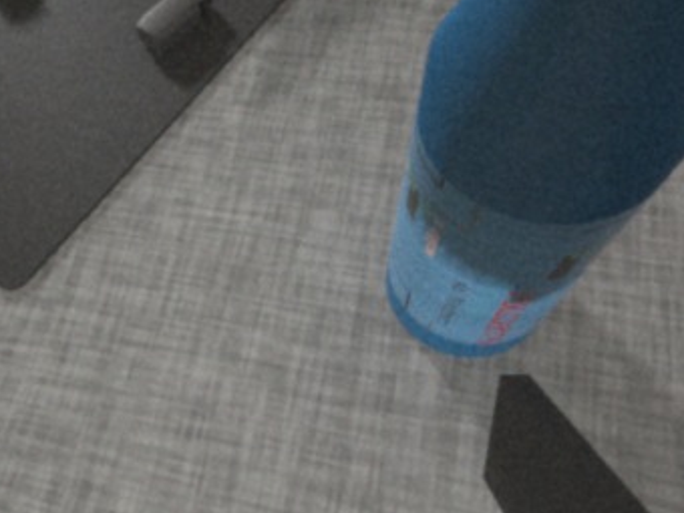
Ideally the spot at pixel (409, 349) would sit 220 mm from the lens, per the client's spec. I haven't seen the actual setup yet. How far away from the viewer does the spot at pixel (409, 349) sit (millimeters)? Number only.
227

